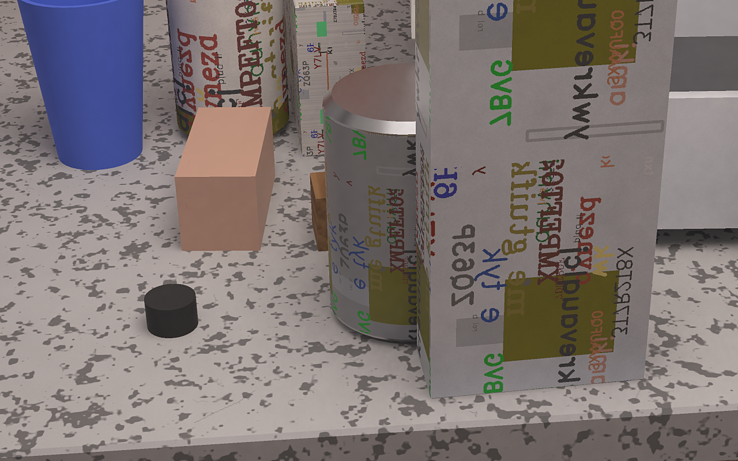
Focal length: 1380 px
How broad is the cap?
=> About 0.023 metres across.
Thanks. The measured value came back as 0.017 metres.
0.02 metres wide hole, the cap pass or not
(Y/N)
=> Y.
